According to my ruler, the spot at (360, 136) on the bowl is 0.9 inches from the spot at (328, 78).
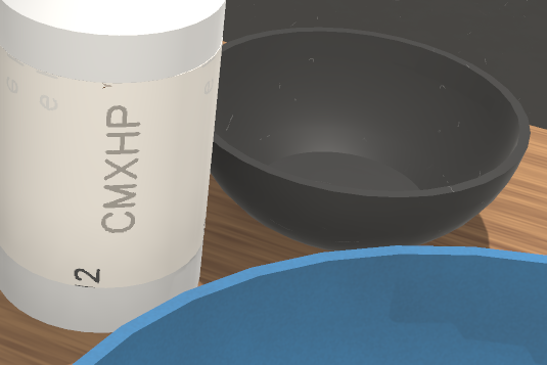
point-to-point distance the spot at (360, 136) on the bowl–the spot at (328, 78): 0.9 inches.
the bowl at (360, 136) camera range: 17.7 inches.
